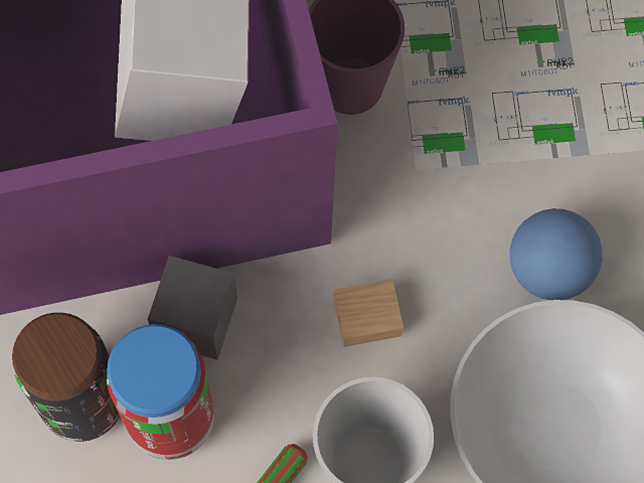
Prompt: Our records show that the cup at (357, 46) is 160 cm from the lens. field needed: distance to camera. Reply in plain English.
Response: Along the camera's viewing axis, the cup at (357, 46) is 160 cm out.

